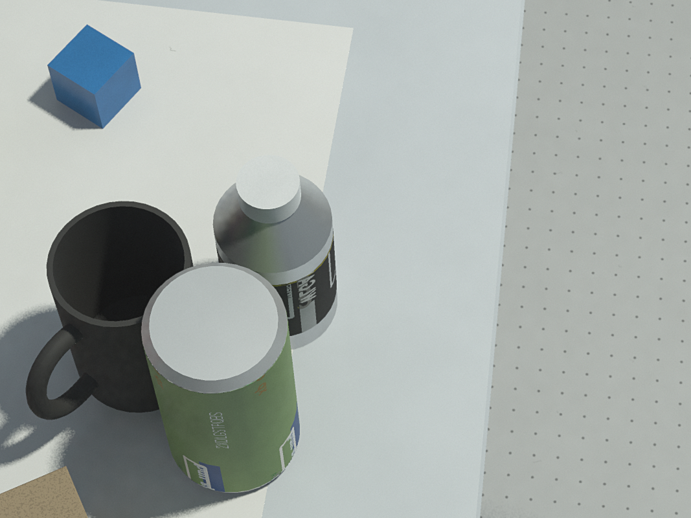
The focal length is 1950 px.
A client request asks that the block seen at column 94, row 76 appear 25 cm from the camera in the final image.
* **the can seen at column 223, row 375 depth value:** 86.2 cm
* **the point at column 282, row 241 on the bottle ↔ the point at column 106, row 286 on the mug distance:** 12 cm
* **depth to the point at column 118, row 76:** 105.8 cm
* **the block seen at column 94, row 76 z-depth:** 105.2 cm
